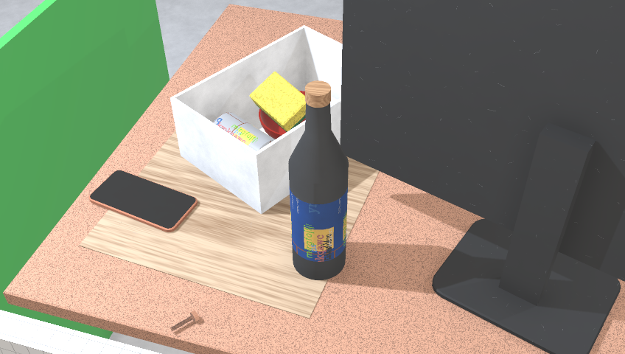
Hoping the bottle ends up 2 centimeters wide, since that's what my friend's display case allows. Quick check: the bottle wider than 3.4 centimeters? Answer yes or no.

Yes.

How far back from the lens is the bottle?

About 86.9 centimeters.

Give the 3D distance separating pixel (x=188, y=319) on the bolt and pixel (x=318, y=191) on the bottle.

About 25 centimeters.

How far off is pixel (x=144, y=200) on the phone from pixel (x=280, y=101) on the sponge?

About 27 centimeters.

